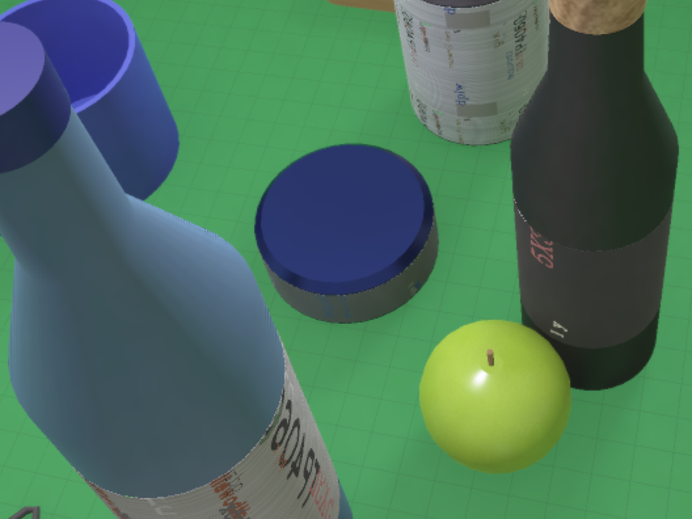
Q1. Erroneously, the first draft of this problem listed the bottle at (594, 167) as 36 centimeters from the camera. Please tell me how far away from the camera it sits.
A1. Around 39 centimeters.

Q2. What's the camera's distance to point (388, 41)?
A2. Around 64 centimeters.

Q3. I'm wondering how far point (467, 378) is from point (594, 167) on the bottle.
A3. Around 12 centimeters.

